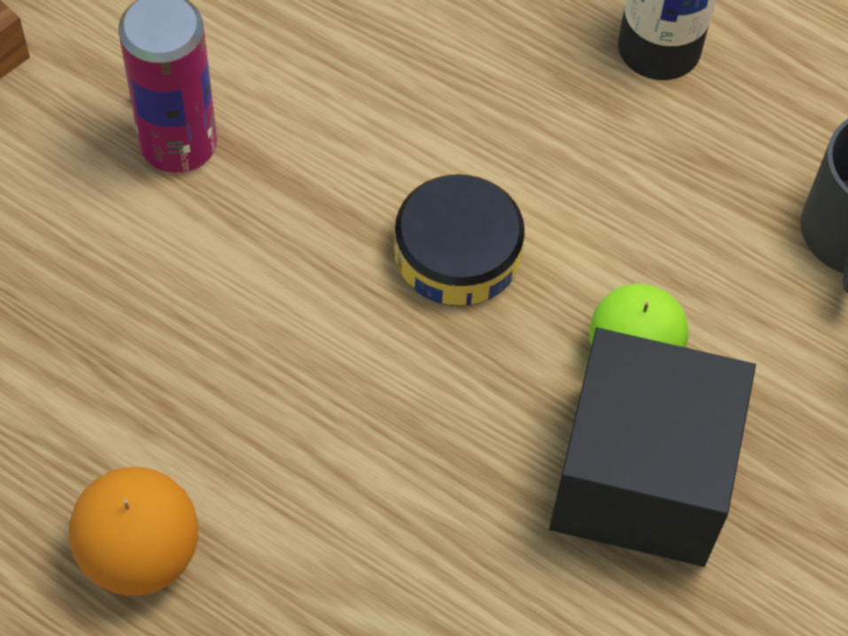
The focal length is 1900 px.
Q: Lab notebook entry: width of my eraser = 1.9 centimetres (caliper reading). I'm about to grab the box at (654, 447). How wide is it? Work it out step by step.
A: Distance from the camera ~ 111.0 cm
Edge pixels: (573, 428), (737, 467)
Span in the image = sqrt((737 - 573)**2 + (467 - 428)**2) = 169 px
Physical span = distance from the camera * span in the image / focal length = 111.0 * 169 / 1900 = 9.9 cm
